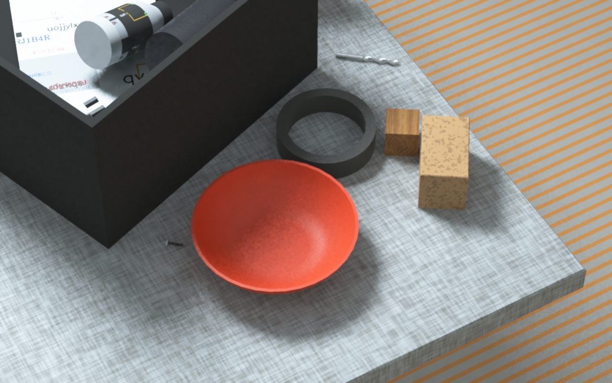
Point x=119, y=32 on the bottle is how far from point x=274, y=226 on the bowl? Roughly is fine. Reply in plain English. Roughly 24 centimetres in a straight line.
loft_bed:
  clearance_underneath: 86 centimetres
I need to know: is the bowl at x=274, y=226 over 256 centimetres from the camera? No
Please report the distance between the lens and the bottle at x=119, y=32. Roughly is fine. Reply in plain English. 173 centimetres.
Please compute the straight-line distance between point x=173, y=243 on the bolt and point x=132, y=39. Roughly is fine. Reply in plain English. Roughly 21 centimetres.
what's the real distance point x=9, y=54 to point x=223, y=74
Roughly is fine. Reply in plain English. Around 27 centimetres.
